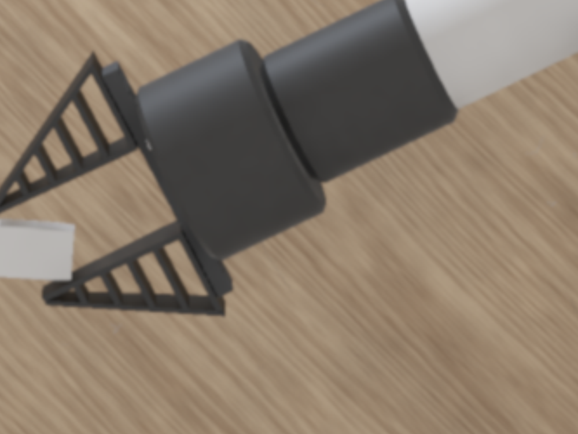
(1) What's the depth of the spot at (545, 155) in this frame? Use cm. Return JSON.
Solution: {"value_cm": 135}
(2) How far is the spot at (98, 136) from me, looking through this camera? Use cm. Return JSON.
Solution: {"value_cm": 119.3}
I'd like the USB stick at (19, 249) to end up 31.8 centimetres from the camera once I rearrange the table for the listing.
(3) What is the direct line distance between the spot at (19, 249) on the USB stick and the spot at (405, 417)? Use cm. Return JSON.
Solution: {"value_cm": 18.1}
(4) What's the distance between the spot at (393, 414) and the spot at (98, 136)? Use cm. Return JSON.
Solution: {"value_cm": 18.6}
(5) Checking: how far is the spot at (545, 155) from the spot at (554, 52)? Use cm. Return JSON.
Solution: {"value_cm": 17.2}
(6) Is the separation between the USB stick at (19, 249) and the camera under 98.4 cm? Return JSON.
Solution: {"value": false}
